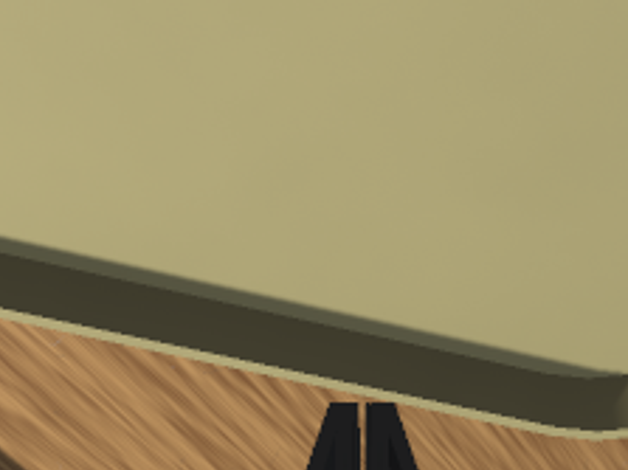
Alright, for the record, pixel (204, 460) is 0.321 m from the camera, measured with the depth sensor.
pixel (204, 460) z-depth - 0.321 m.
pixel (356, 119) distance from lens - 0.224 m.
